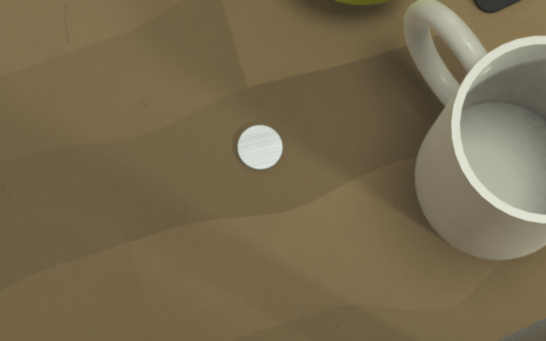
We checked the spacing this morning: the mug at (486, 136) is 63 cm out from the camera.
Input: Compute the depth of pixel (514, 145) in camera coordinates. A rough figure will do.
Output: Seen from the camera, pixel (514, 145) lies at a depth of 63 cm.
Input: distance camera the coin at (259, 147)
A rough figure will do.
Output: Along the camera's viewing axis, the coin at (259, 147) is 63 cm out.
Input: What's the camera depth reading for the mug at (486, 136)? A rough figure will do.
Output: The depth of the mug at (486, 136) is 63 cm.
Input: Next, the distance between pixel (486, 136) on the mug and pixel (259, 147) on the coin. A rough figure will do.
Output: The Euclidean distance from pixel (486, 136) on the mug to pixel (259, 147) on the coin measures 8 cm.
